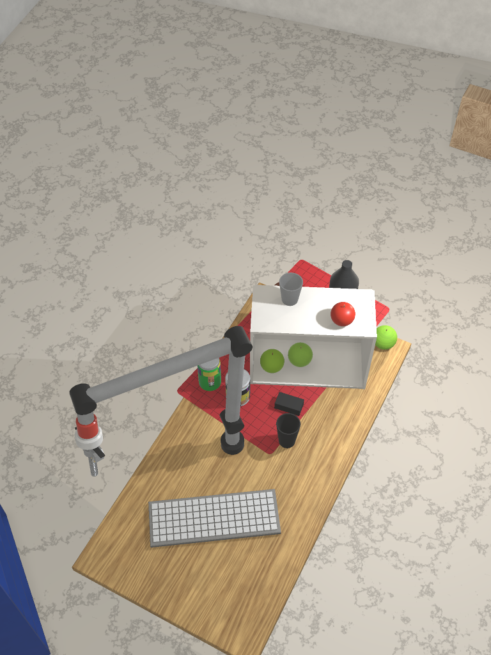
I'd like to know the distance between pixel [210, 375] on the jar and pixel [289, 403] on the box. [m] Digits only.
0.25
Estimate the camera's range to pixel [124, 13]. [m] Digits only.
4.99
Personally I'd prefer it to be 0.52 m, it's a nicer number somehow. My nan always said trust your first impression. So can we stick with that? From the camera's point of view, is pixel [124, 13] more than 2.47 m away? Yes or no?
Yes.
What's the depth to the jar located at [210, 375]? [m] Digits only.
2.42
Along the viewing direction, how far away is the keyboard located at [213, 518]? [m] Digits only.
2.24
